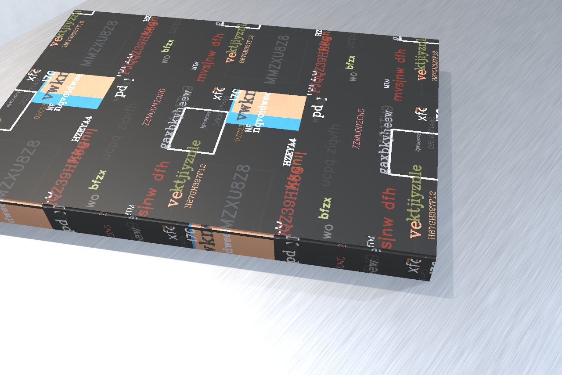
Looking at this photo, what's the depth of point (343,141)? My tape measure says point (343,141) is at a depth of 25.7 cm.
25.7 cm
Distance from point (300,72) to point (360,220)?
9.6 cm
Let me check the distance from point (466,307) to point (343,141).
8.6 cm
